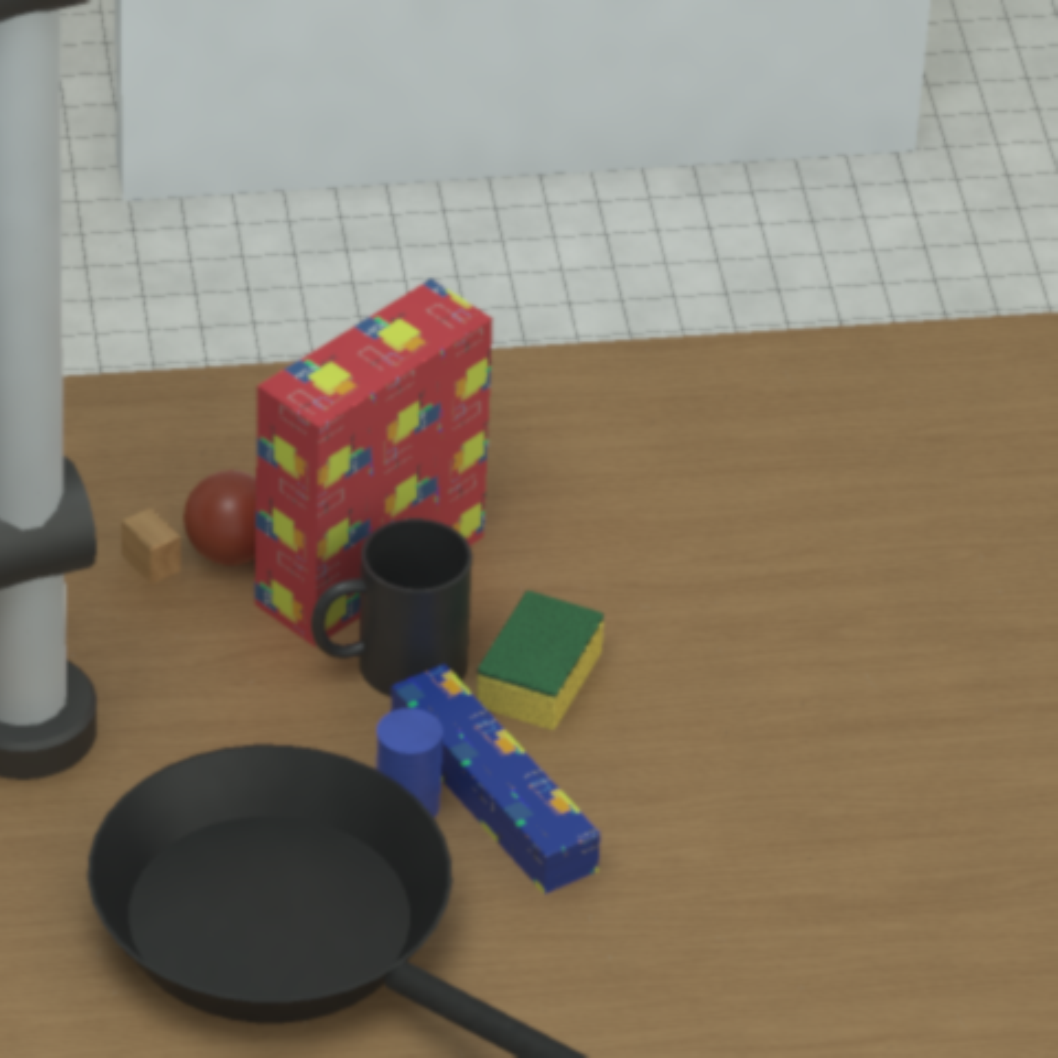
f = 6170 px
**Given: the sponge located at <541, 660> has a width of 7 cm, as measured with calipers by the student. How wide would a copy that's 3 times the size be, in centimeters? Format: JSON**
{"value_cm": 21}

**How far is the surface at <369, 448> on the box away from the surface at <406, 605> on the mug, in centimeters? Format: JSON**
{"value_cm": 12}

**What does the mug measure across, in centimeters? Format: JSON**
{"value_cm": 11}

